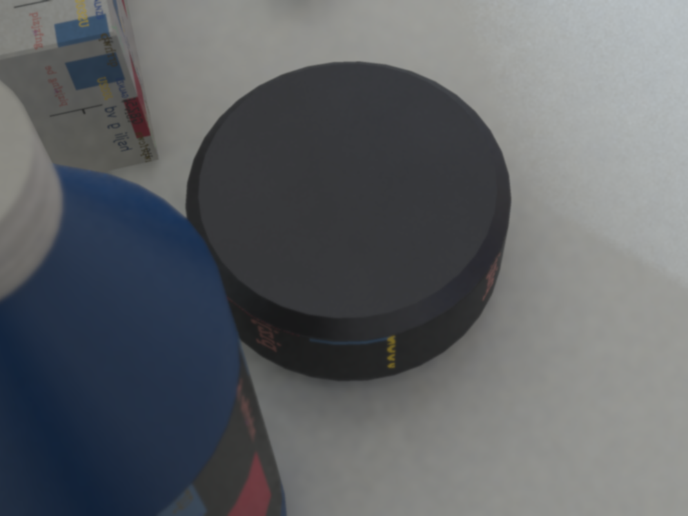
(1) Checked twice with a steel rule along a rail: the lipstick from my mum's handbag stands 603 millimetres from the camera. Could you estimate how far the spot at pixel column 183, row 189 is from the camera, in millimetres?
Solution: 323 millimetres
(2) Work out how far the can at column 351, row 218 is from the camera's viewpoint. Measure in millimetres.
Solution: 276 millimetres
